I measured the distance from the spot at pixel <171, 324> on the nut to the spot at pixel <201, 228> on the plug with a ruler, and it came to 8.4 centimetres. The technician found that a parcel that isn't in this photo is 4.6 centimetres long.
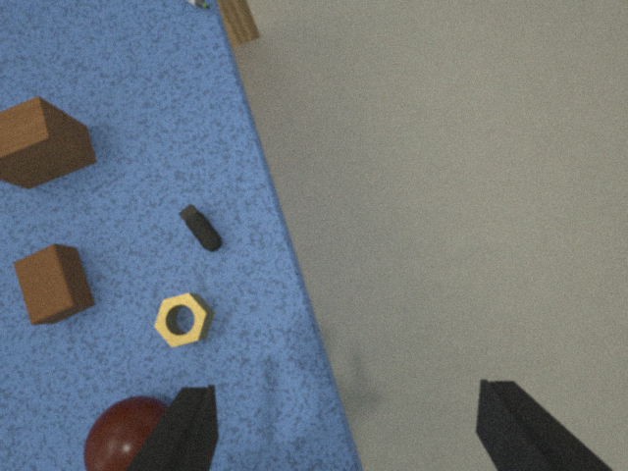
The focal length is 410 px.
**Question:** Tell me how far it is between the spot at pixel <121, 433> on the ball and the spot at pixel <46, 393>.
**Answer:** 12.6 centimetres

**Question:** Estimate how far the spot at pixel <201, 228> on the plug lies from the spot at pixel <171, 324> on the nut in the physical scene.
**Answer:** 8.4 centimetres

